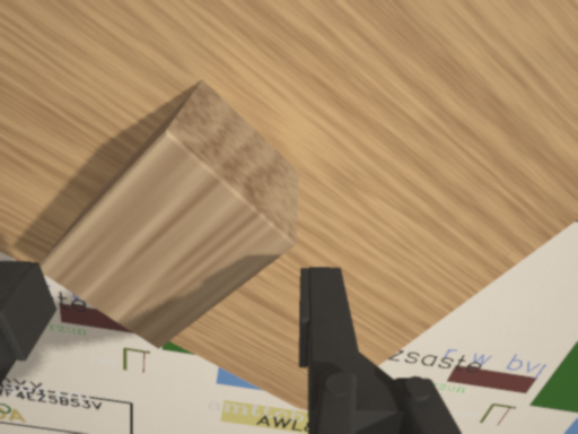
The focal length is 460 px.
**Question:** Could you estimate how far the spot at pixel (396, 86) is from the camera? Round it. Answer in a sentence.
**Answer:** In camera coordinates, the spot at pixel (396, 86) has a depth of 16 cm.

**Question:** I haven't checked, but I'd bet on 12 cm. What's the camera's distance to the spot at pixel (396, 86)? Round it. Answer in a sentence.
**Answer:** The z-distance from the camera to the spot at pixel (396, 86) is 16 cm.

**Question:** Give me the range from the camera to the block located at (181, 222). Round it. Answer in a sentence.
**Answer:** The camera is separated from the block located at (181, 222) by 14 cm.

